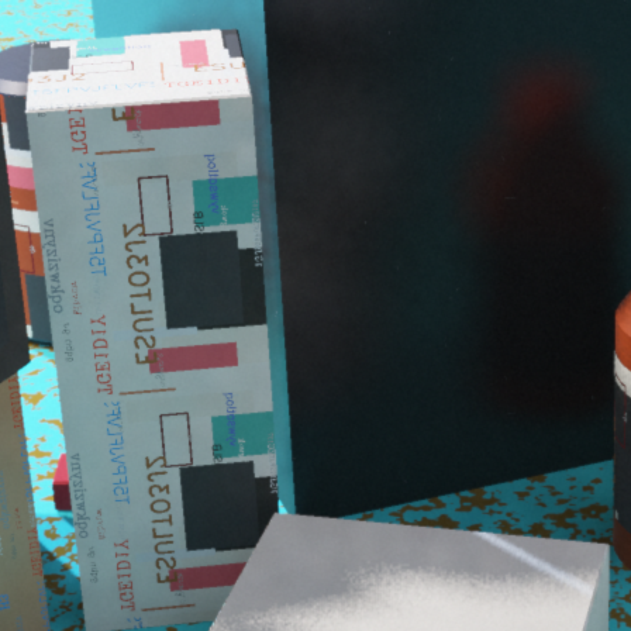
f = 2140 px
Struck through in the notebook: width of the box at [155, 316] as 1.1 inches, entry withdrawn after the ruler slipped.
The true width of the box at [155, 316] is 2.7 inches.
